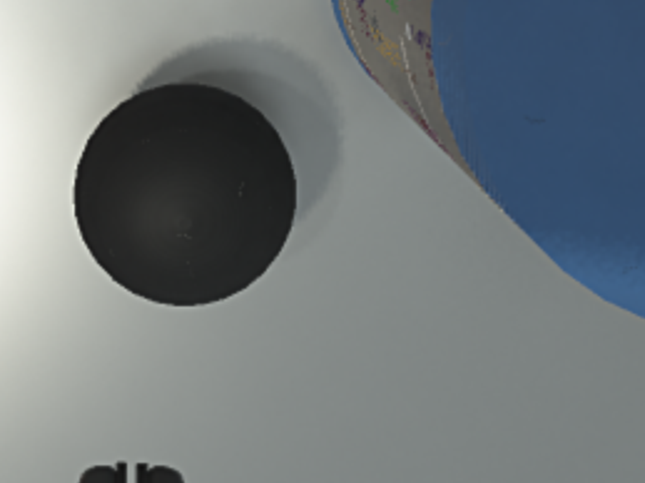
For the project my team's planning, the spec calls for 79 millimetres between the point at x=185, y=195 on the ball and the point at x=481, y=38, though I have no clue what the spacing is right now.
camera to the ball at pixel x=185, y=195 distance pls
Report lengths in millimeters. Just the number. 225
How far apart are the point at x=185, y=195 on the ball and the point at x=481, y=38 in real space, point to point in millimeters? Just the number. 98
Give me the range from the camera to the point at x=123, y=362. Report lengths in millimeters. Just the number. 277
